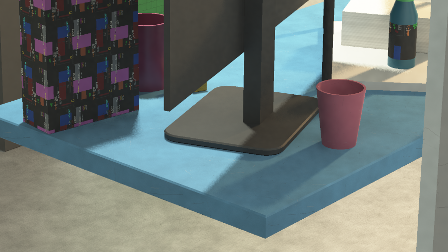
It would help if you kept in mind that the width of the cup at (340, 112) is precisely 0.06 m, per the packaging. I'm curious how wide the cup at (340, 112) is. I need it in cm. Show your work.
True span = 6.0 cm (as stated)
So the width is 6.0 cm.
